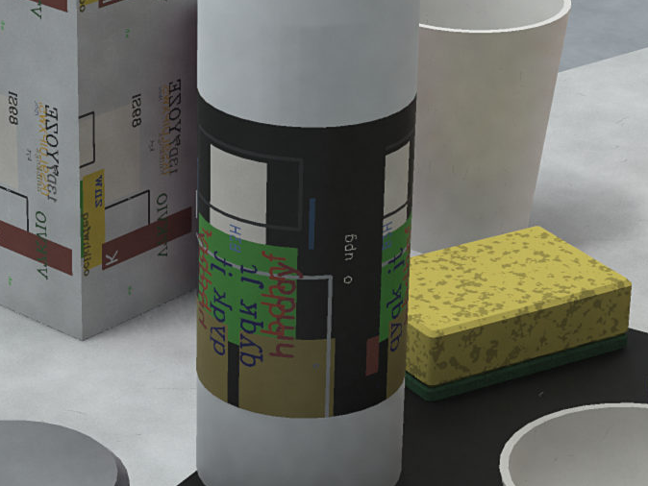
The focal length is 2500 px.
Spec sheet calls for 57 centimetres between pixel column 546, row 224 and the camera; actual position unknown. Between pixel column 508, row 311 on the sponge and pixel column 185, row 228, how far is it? Around 14.9 centimetres.
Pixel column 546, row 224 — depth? Around 113.6 centimetres.
